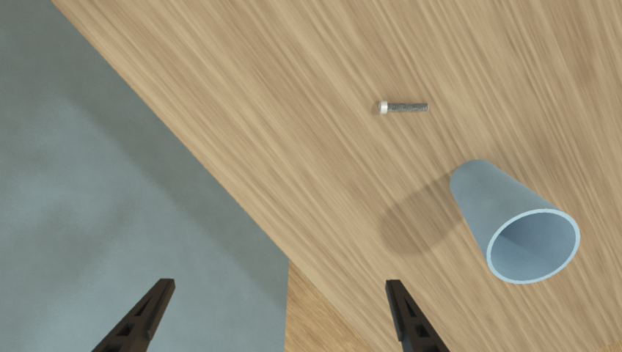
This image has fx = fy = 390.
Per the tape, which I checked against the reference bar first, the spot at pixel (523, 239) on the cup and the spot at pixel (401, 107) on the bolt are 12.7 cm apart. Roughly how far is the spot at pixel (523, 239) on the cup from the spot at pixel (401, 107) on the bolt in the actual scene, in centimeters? 12.7 cm.
